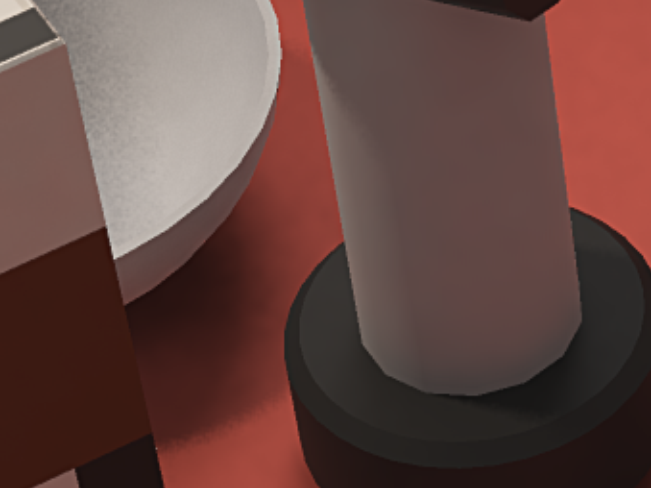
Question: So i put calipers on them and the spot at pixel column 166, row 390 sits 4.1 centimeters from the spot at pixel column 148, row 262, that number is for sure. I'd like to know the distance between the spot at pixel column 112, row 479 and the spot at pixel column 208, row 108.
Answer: 21.9 centimeters.

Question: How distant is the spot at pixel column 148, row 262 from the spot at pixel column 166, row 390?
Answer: 4.1 centimeters.

